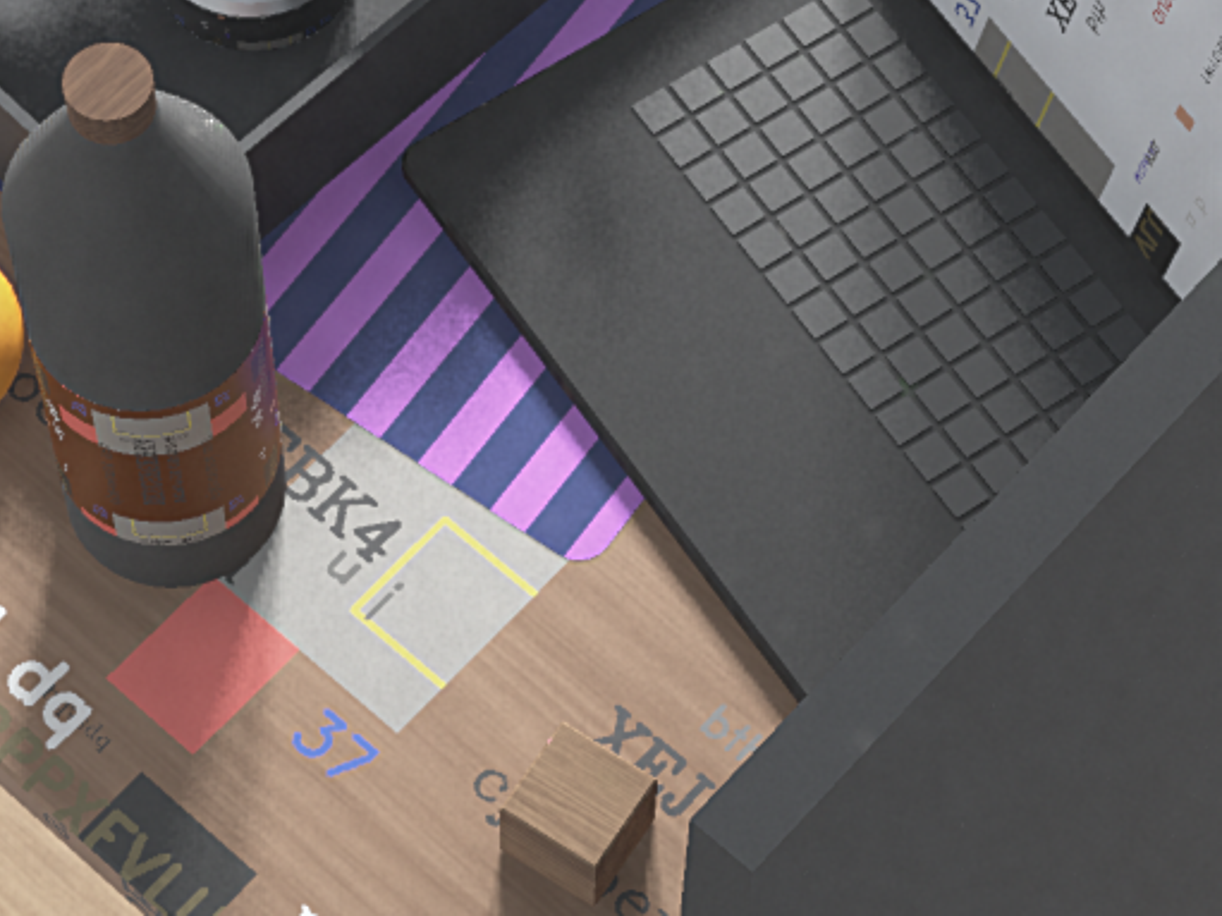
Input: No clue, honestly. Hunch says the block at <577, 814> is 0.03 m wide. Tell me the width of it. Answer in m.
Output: 0.05 m
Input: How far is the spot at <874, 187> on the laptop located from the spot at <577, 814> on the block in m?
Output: 0.31 m
